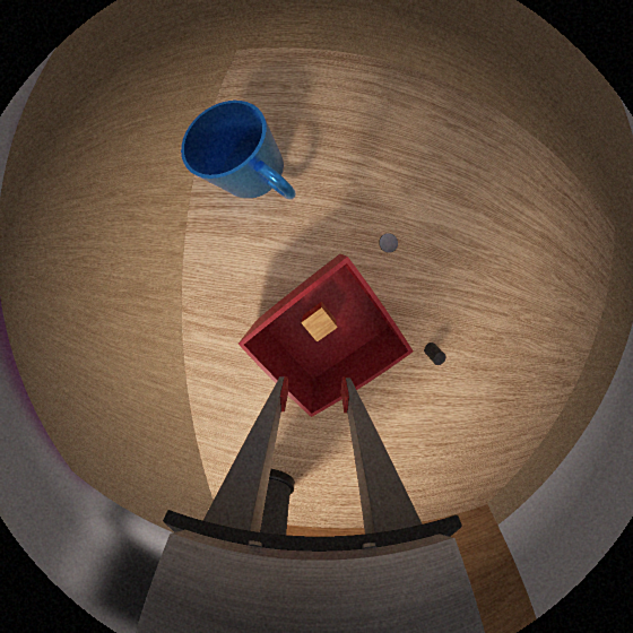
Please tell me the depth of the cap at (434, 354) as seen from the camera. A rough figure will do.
26 centimetres
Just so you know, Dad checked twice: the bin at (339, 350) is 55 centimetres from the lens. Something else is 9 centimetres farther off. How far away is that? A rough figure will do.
64 centimetres
